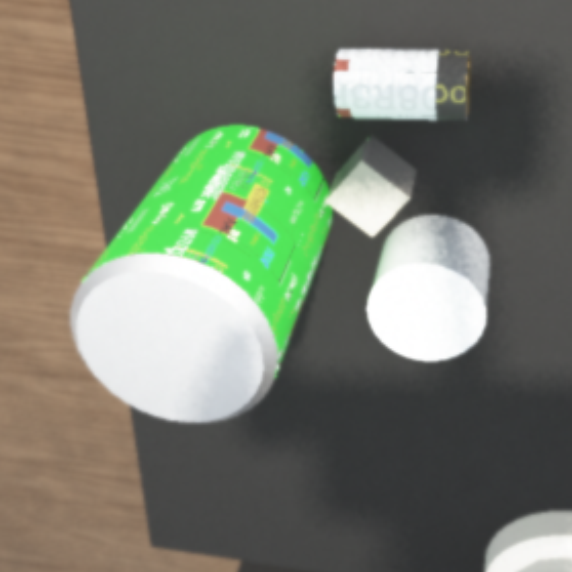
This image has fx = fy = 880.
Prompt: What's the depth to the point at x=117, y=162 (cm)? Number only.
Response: 40.6

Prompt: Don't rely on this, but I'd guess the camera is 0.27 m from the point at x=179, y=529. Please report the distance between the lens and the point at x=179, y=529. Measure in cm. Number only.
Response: 54.5

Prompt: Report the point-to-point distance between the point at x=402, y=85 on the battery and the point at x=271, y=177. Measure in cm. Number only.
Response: 6.3

